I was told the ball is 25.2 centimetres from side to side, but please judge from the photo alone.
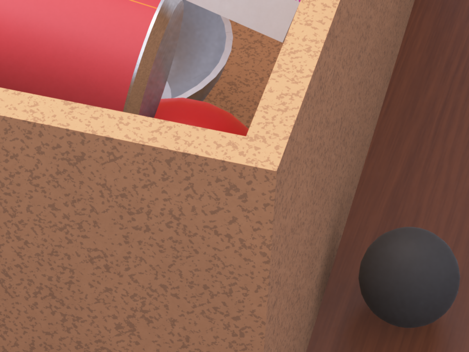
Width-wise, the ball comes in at 3.9 centimetres.
